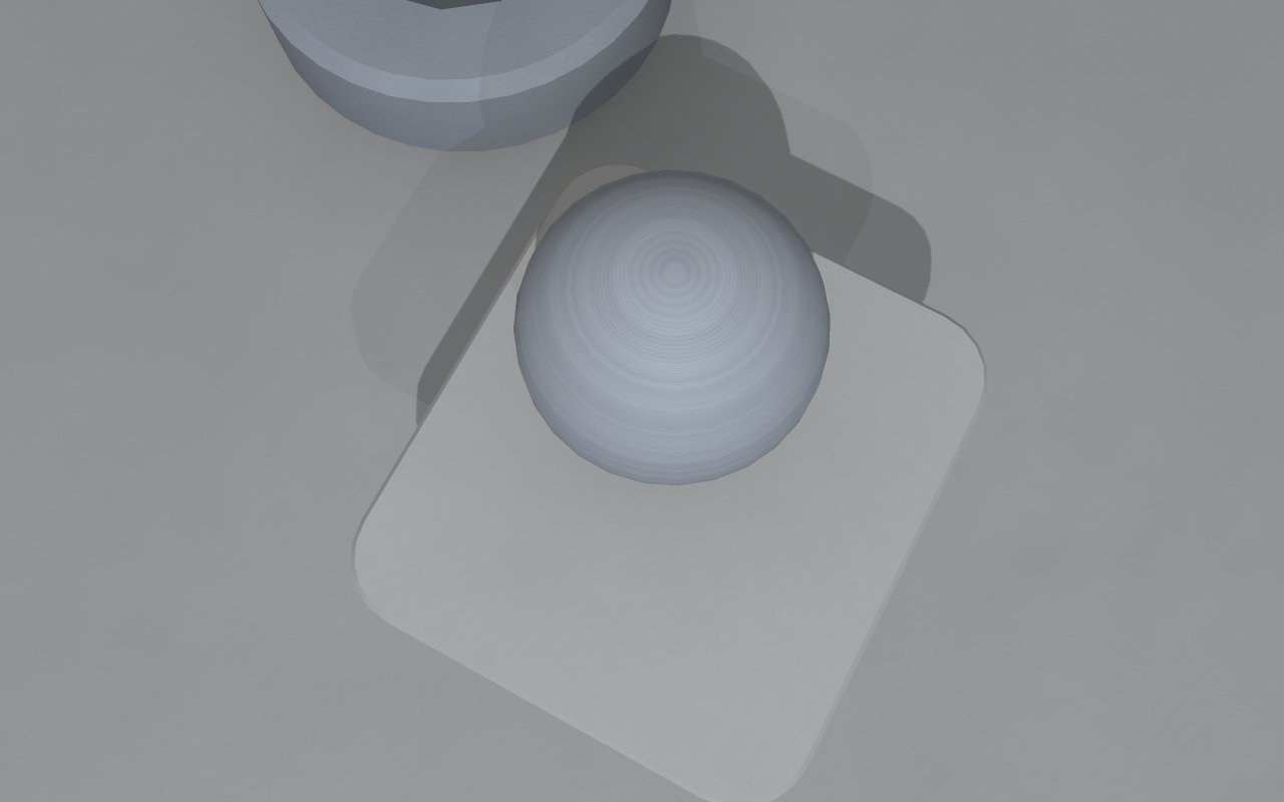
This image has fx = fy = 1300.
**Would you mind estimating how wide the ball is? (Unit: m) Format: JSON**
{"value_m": 0.054}

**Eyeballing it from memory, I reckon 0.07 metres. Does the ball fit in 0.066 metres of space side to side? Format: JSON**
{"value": true}

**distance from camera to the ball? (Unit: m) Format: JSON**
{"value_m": 0.207}

